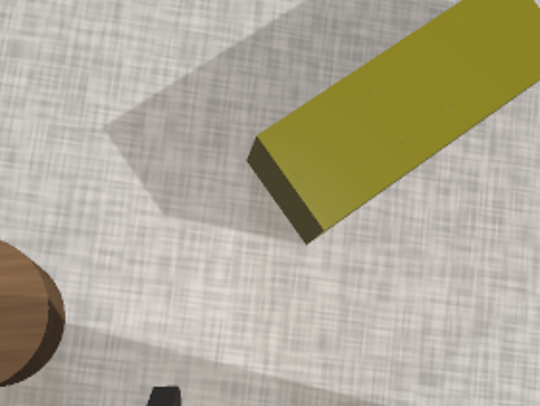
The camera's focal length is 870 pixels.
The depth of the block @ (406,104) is 0.204 metres.
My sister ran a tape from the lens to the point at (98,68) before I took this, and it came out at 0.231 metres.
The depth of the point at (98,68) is 0.231 metres.
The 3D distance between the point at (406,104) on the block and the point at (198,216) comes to 0.061 metres.
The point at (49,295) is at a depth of 0.19 metres.
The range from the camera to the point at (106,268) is 0.222 metres.
